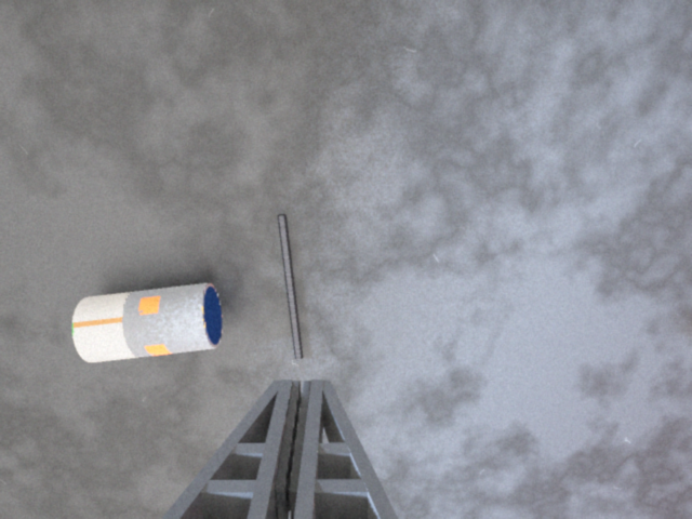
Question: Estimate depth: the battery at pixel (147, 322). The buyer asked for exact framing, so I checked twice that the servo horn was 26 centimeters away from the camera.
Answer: The battery at pixel (147, 322) sits about 18.8 centimeters away.

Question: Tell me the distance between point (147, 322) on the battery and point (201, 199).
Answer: They're about 5.1 centimeters apart.

